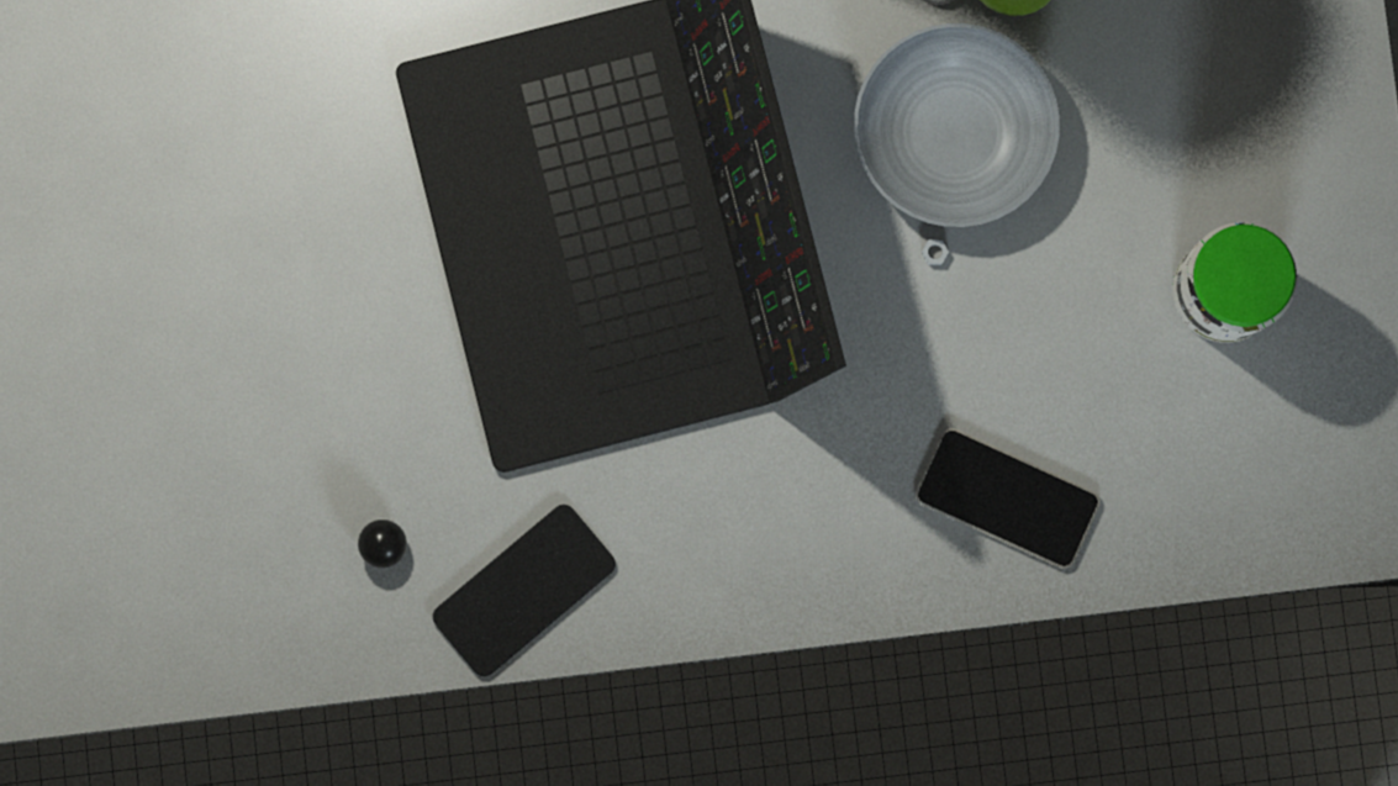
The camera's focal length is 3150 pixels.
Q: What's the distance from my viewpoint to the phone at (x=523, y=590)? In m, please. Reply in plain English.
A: The distance between the lens and the phone at (x=523, y=590) is 2.56 m.
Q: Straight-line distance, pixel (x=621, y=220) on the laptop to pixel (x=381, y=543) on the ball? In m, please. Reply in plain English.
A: The direct distance between pixel (x=621, y=220) on the laptop and pixel (x=381, y=543) on the ball works out to 0.33 m.
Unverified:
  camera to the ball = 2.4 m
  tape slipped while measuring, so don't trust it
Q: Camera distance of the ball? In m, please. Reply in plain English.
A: The z-distance from the camera to the ball is 2.53 m.
